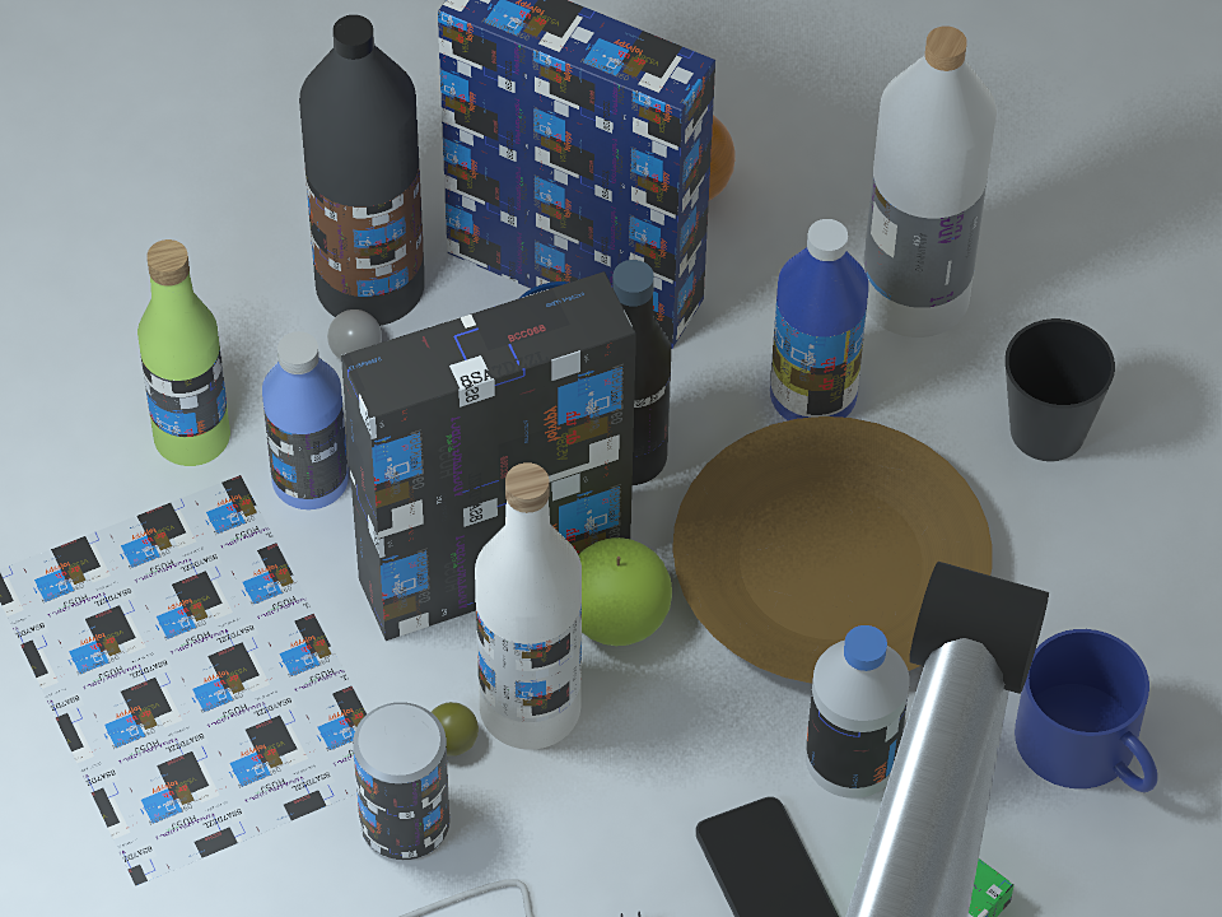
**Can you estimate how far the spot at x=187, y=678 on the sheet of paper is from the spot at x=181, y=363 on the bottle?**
24 centimetres or so.

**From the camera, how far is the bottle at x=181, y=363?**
I'd estimate 295 centimetres.

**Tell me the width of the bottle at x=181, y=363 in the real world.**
6 centimetres wide.

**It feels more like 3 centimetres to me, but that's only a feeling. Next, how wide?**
Looks like 6 centimetres.

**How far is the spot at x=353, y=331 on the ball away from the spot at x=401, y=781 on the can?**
approx 46 centimetres

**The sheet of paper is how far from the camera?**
The depth is 295 centimetres.

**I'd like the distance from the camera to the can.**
Around 277 centimetres.

